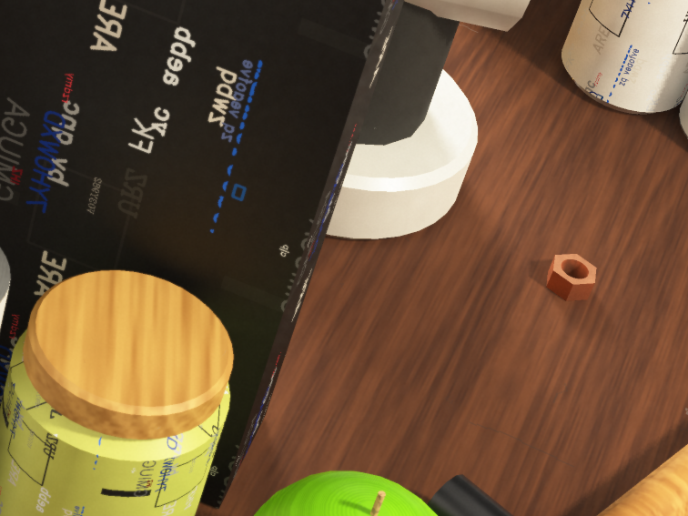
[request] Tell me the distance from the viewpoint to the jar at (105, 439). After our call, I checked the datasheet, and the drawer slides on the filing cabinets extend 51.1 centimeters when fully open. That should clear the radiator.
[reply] 70 centimeters
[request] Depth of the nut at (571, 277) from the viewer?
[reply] 94.9 centimeters
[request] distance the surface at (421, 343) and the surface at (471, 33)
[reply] 24.4 centimeters
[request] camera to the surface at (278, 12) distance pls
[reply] 67.4 centimeters
